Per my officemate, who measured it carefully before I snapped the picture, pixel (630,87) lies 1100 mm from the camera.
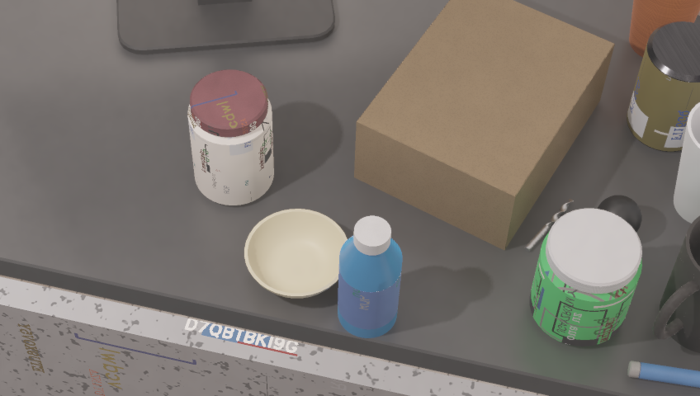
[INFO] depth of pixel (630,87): 1100 mm
